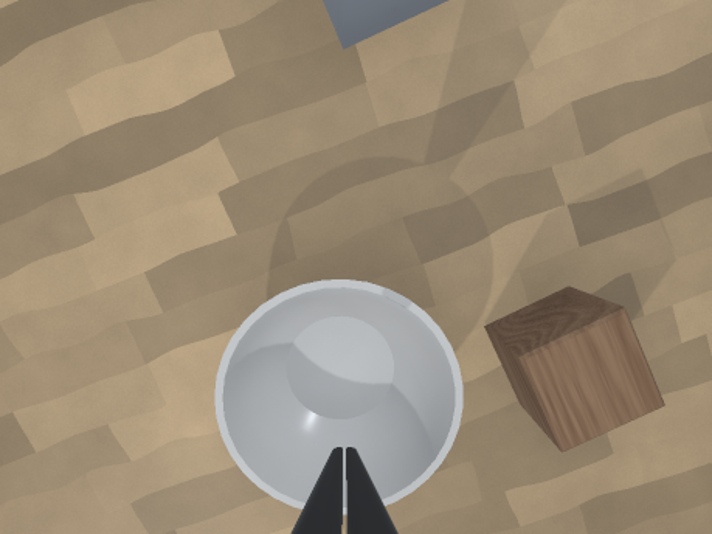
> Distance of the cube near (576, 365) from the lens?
15.6 cm
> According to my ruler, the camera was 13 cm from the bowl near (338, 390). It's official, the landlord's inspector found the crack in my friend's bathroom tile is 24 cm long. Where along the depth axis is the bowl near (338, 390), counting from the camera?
13 cm
